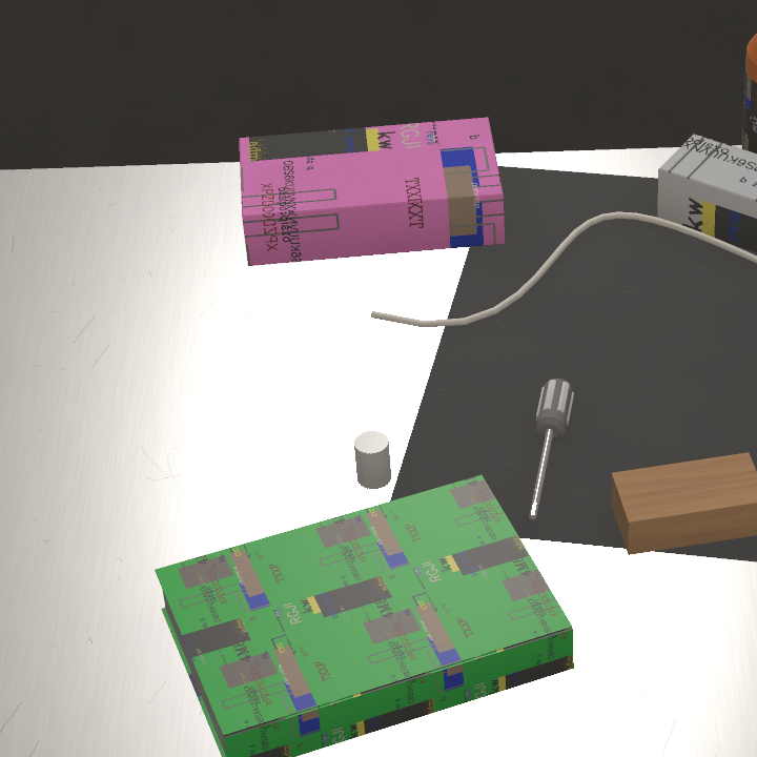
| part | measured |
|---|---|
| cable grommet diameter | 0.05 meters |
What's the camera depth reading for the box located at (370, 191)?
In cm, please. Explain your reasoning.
Actual size: about 16.5 cm
Endpoints: (241, 202), (499, 179)
Apparent size = sqrt((499 - 241)^2 + (202 - 179)^2) = 259 px
Focal length: about 2340 px
Distance from the camera = focal length * actual size / apparent size = 2340 * 16.5 / 259 = 149.1 cm
